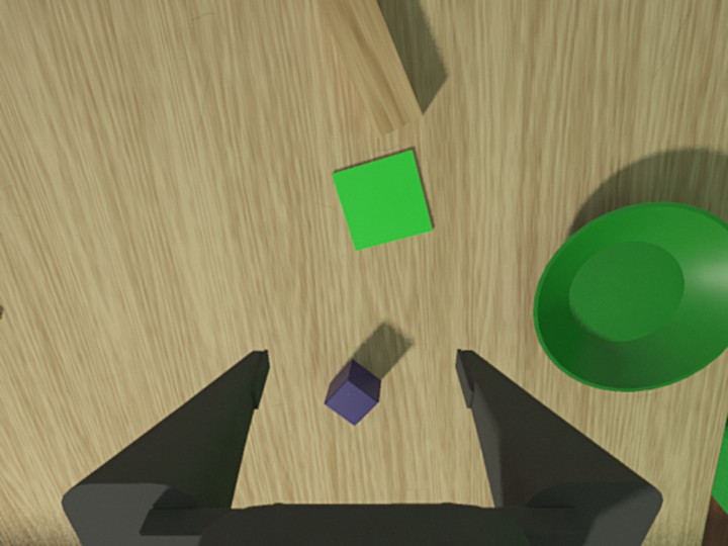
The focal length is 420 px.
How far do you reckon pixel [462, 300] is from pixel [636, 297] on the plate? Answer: About 0.124 metres
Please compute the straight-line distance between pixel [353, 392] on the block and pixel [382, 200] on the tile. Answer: About 0.148 metres
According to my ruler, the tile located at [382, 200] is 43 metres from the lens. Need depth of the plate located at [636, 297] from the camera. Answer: About 0.309 metres
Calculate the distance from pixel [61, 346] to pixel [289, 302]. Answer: About 0.218 metres
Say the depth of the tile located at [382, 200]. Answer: It looks closer to 0.306 metres, so I'd double-check that 43 metres.
